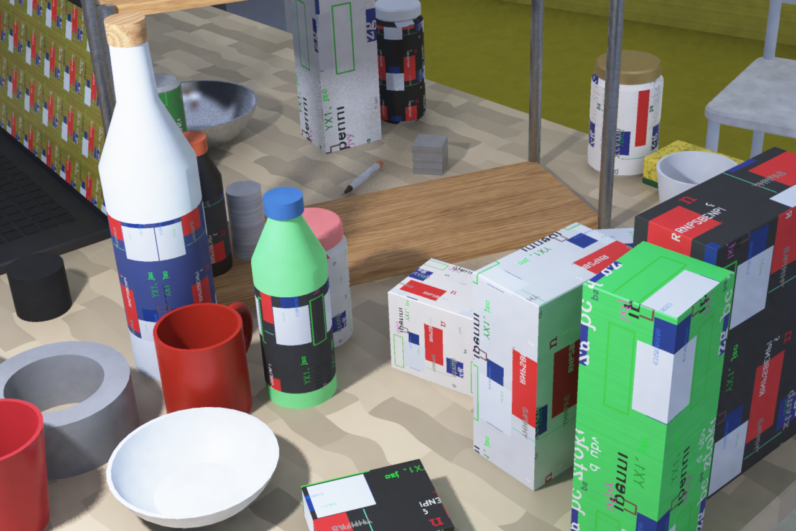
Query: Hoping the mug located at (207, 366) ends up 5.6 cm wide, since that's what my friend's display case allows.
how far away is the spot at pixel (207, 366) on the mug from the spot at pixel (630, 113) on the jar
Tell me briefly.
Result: Roughly 57.6 cm in a straight line.
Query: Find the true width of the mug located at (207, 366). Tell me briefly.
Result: Around 6.8 cm across.
